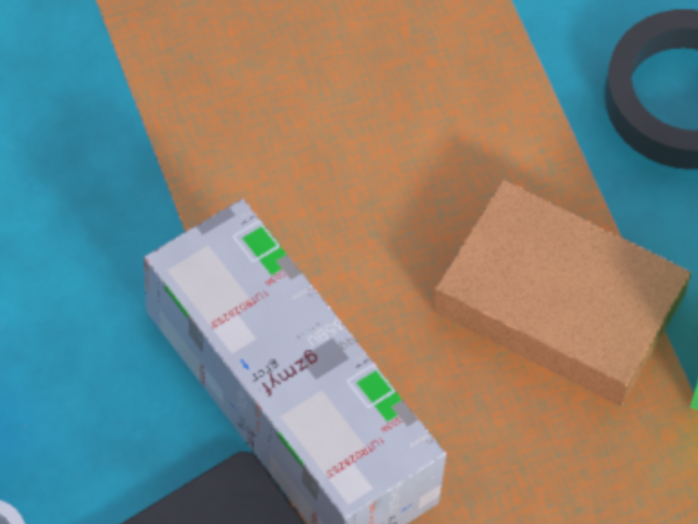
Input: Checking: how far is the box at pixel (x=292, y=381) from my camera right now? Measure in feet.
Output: 5.6 feet
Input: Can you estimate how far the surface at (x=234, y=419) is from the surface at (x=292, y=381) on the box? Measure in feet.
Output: 0.2 feet
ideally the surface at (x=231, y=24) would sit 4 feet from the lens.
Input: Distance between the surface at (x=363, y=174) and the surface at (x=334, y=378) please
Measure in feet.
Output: 0.6 feet
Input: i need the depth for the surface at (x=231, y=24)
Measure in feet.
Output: 6.2 feet
